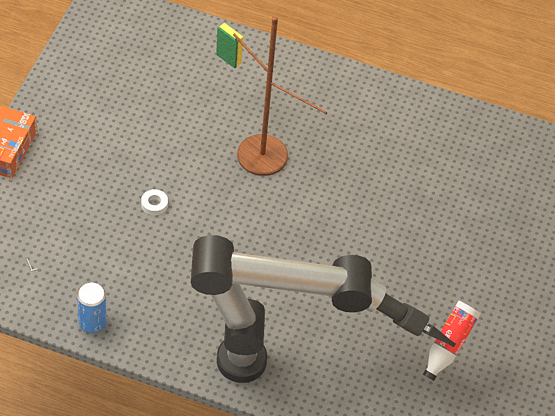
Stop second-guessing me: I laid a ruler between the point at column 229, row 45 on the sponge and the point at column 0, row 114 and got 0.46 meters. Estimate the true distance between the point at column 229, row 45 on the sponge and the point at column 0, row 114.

According to the information above, 0.46 meters.

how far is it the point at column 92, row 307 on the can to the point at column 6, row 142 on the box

I get 0.42 meters.

